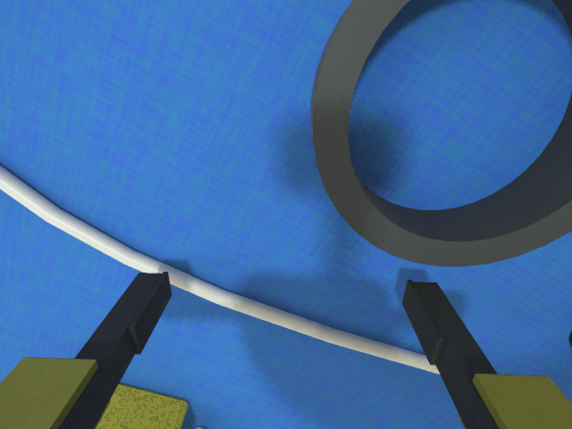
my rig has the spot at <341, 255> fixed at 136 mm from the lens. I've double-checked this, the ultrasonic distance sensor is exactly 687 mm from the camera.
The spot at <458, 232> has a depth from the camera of 108 mm.
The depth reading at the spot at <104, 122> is 115 mm.
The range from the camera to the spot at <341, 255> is 136 mm.
